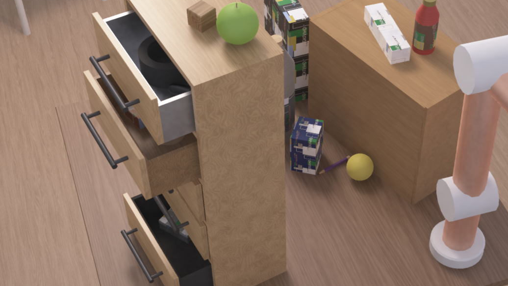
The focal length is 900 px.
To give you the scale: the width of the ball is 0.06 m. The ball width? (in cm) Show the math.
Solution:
True size: about 6.0 cm (as stated)
Answer: 6.0 cm
